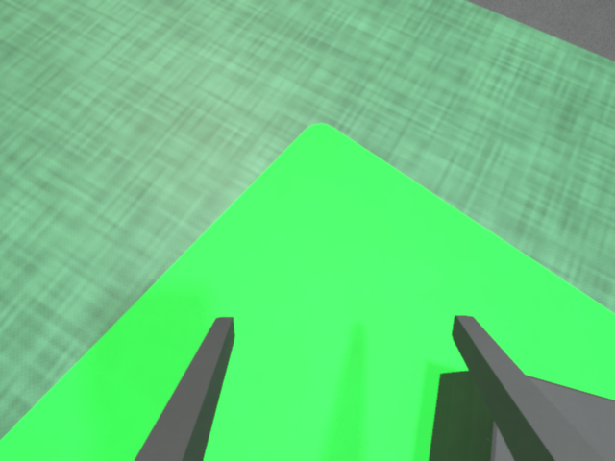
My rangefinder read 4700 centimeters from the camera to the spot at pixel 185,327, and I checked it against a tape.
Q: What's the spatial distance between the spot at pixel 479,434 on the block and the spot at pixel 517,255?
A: Approx. 12 centimeters
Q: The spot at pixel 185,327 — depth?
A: It looks closer to 20.5 centimeters, so I'd double-check that 4700 centimeters.
